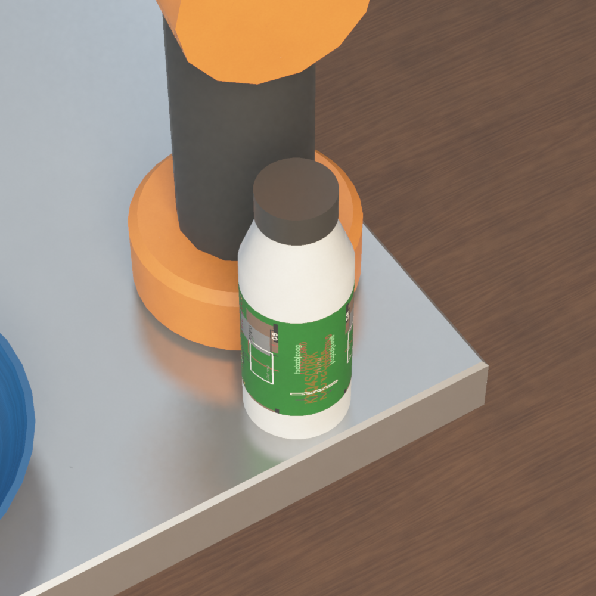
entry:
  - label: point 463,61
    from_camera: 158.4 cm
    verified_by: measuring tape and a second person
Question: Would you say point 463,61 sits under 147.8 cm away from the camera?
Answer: no

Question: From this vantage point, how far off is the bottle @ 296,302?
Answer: 53.1 cm

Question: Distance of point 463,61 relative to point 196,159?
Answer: 104.6 cm

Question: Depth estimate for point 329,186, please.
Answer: 52.1 cm

